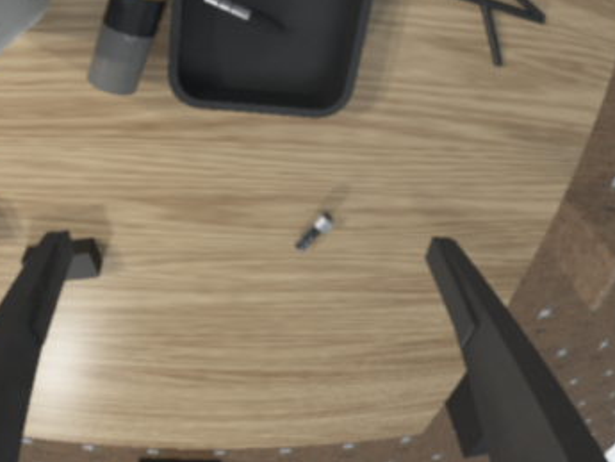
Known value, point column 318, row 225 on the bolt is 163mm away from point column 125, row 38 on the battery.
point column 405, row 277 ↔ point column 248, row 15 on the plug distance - 229mm
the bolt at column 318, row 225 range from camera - 304mm
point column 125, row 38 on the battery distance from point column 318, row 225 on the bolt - 163mm
